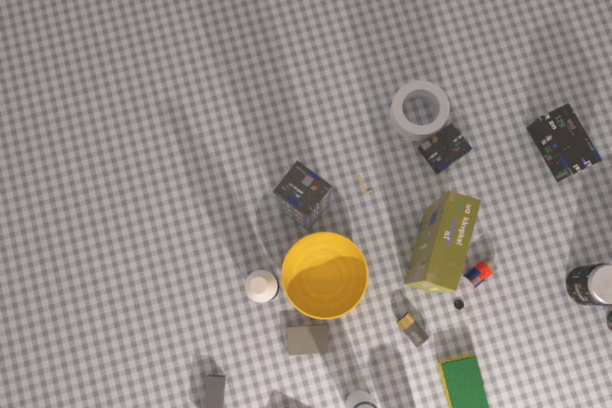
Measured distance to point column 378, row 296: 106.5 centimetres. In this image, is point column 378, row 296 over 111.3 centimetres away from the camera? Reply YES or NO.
NO
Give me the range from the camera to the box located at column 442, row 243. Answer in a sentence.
The depth is 88.4 centimetres.
